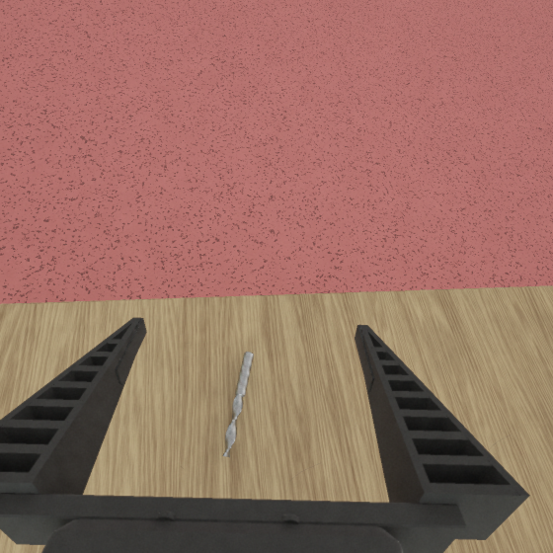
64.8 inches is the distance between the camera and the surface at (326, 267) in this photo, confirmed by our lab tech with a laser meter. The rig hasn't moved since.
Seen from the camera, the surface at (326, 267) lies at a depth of 64.8 inches.
